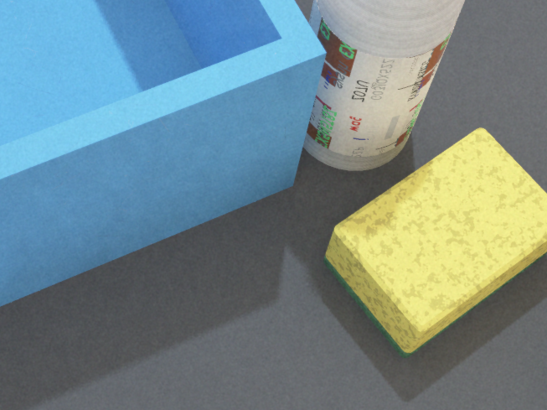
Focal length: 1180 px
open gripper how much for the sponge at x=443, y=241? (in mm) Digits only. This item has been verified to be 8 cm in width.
80
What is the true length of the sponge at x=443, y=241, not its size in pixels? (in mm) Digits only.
123
